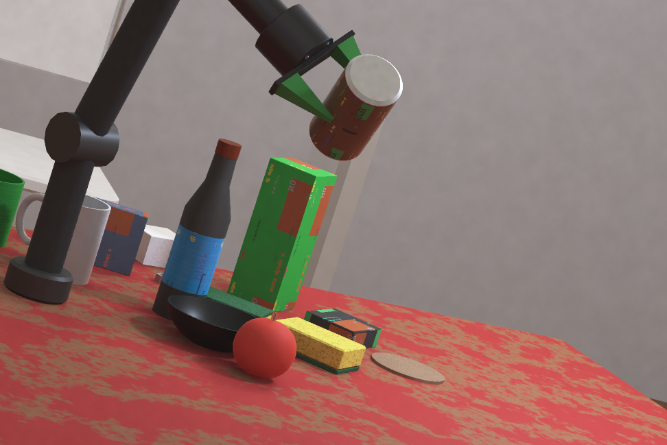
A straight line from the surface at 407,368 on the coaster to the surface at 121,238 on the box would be 41 centimeters long.
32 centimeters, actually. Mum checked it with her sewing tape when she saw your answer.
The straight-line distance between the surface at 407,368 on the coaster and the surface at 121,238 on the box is 32 centimeters.
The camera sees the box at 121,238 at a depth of 253 centimeters.
